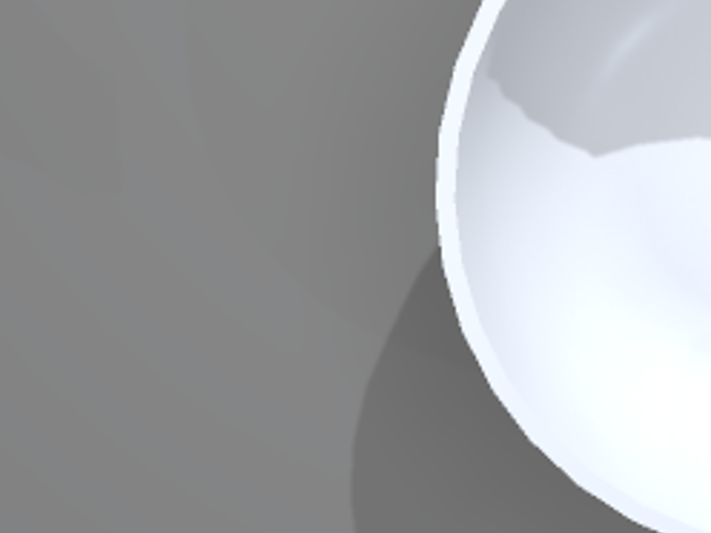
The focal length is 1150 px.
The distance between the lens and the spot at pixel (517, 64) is 19.1 centimeters.
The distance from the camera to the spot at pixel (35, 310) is 22.2 centimeters.
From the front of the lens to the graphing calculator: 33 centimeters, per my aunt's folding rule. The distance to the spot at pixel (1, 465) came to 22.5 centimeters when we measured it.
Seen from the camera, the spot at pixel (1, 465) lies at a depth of 22.5 centimeters.
